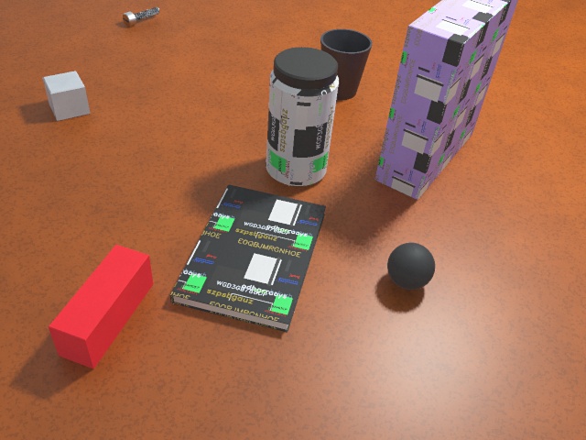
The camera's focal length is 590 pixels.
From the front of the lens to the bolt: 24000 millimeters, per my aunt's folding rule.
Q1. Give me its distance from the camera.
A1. About 987 millimeters, going by the photo. Is 24000 millimeters a typo?

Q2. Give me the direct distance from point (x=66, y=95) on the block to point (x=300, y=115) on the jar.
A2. around 330 millimeters

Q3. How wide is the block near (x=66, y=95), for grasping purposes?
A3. around 49 millimeters

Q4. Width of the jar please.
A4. around 72 millimeters

